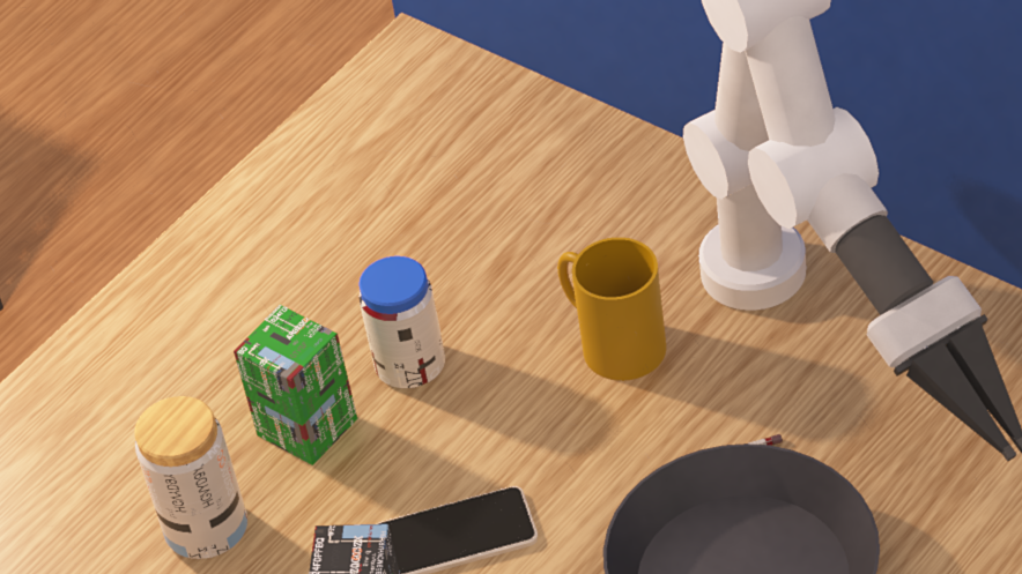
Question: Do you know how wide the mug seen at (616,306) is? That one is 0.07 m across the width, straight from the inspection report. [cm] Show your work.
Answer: True size = 7.0 cm (as stated)
So the width is 7.0 cm.
